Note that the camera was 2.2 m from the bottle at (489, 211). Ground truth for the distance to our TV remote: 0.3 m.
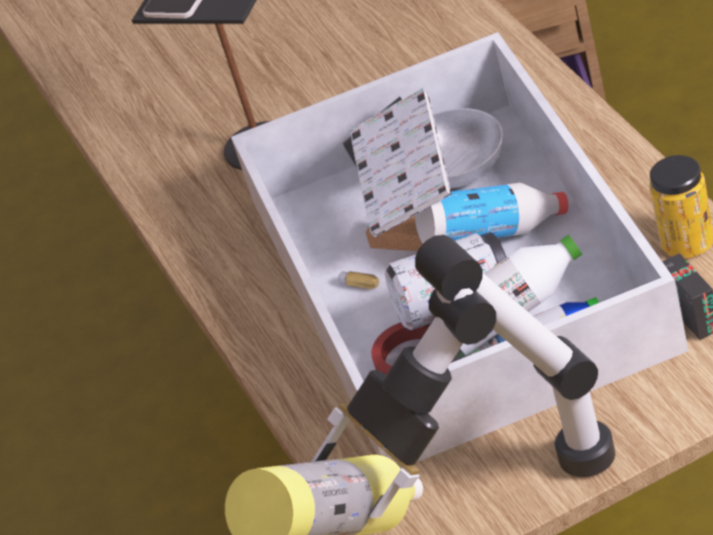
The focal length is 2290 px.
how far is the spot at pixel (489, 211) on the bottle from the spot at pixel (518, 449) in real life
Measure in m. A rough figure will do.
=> 0.3 m
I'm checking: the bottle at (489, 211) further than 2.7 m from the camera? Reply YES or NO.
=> NO
